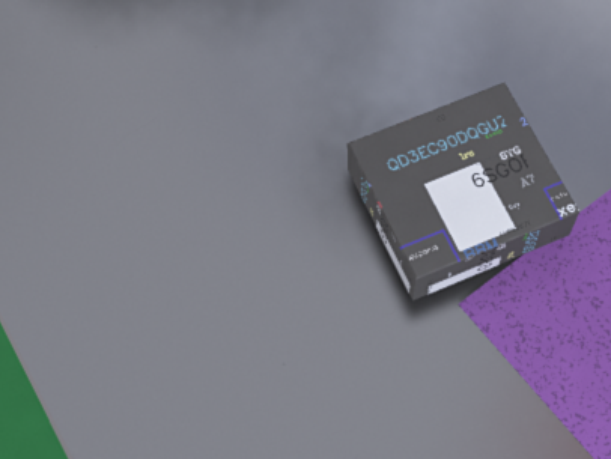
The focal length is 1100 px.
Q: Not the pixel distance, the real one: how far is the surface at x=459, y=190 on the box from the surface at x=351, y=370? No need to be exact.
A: 10 cm.
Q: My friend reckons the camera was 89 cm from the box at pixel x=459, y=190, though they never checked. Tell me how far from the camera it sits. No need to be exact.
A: 50 cm.
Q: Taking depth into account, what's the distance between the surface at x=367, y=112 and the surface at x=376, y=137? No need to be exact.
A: 4 cm.
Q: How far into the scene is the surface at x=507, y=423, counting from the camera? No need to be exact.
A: 48 cm.
